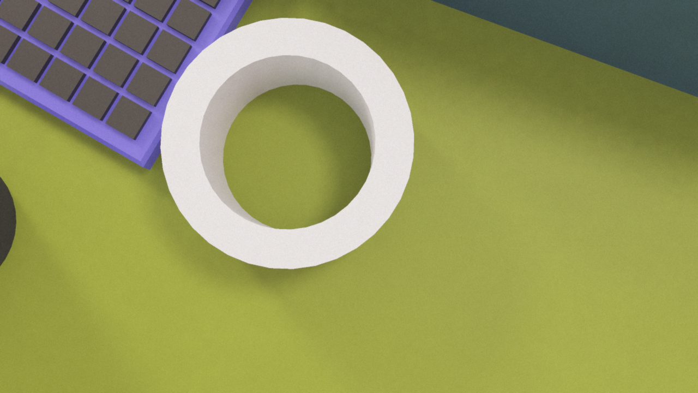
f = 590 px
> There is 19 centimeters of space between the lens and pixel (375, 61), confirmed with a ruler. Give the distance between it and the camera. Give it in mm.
190 mm
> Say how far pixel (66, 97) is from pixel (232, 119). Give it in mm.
approx. 59 mm
